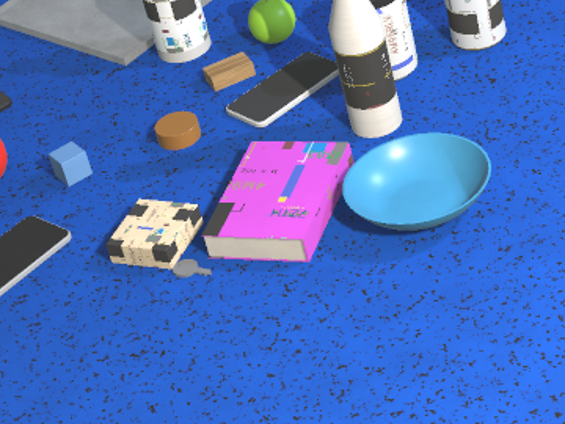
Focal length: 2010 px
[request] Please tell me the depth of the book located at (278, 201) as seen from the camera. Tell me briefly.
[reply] The distance from the camera to the book located at (278, 201) is 2.2 meters.
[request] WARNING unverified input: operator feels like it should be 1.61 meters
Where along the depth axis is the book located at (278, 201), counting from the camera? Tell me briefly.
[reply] Seen from the camera, the book located at (278, 201) lies at a depth of 2.2 meters.
